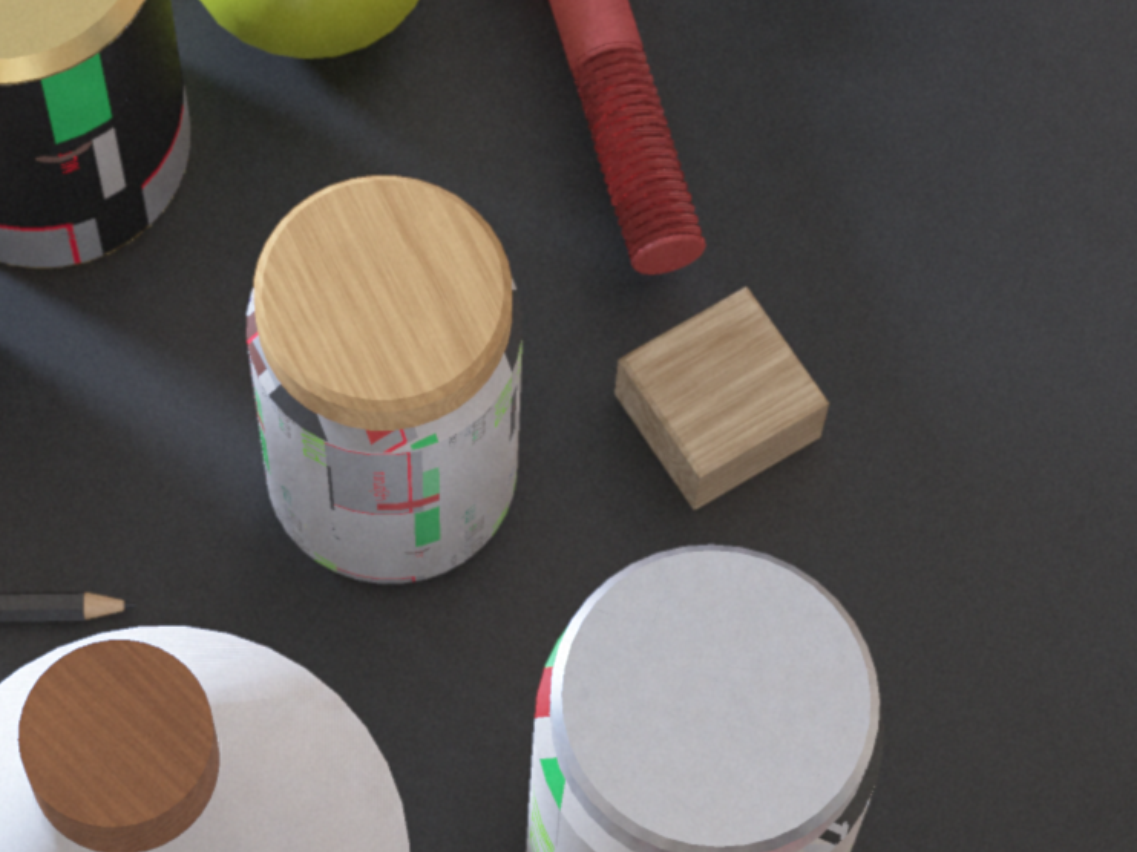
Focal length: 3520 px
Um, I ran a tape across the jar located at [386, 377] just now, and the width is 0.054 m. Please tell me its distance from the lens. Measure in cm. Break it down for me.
Actual size ≈ 5.4 cm (as stated)
Endpoints: (253, 380), (520, 380)
Apparent size = 520 - 253 = 267 px
Distance = focal length · actual size / apparent size = 3520 · 5.4 / 267 = 71.2 cm
